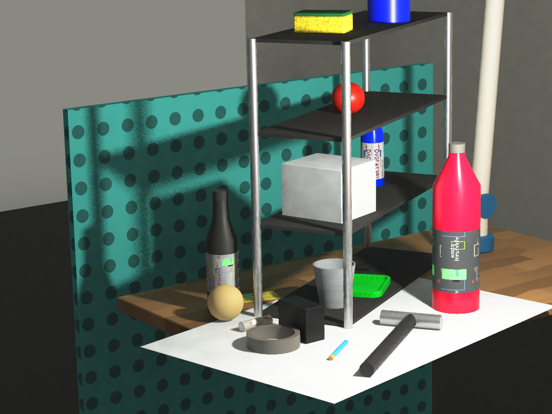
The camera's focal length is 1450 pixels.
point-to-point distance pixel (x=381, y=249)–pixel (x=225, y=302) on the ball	0.59 meters
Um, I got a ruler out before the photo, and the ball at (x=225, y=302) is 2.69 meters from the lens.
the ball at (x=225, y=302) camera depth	2.69 meters
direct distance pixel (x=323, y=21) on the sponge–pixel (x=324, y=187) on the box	0.3 meters
